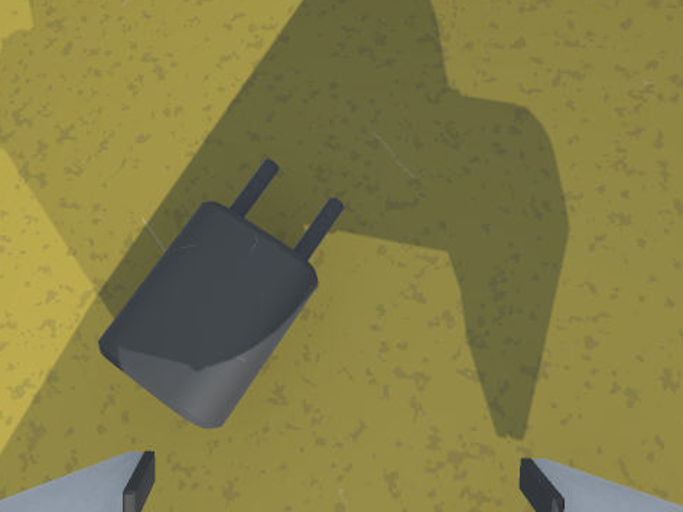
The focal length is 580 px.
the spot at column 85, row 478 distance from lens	10 cm
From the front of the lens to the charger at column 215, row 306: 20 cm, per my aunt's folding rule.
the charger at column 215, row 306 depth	20 cm
